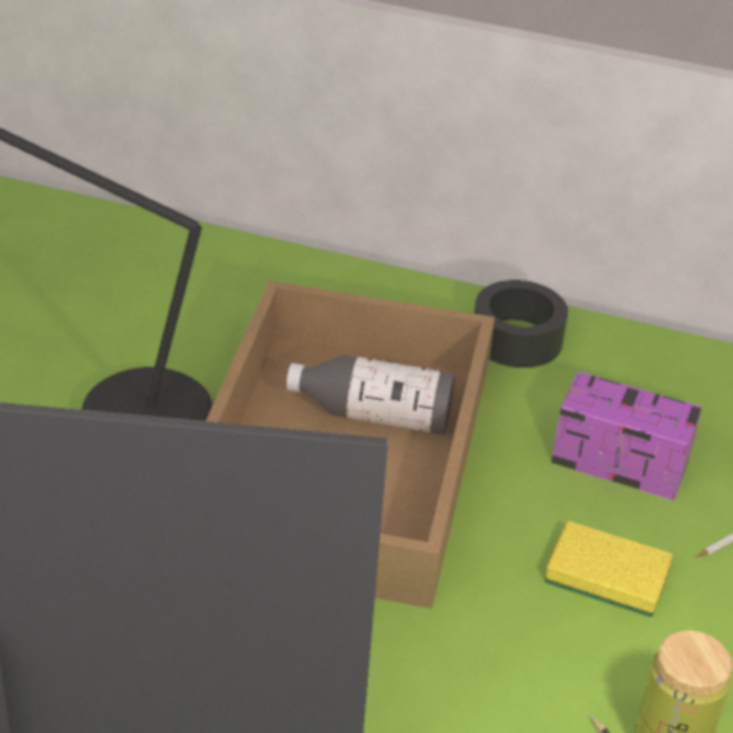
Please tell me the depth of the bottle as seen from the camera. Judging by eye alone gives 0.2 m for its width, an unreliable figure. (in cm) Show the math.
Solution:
Real size ~ 6.5 cm
Endpoints: (364, 421), (374, 361)
Size in the image = sqrt((374 - 364)**2 + (421 - 361)**2) = 61 px
Focal length ~ 1540 px
Distance = focal length * real size / size in the image = 1540 * 6.5 / 61 = 164.1 cm
